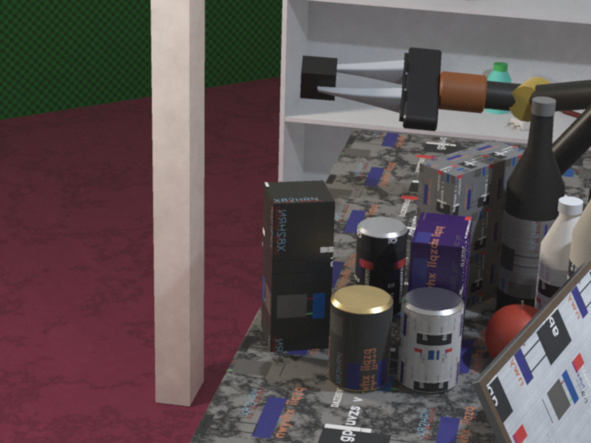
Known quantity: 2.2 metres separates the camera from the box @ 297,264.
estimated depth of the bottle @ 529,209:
2.3 metres
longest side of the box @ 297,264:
0.27 metres
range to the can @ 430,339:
2.11 metres
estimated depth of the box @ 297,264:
2.2 metres
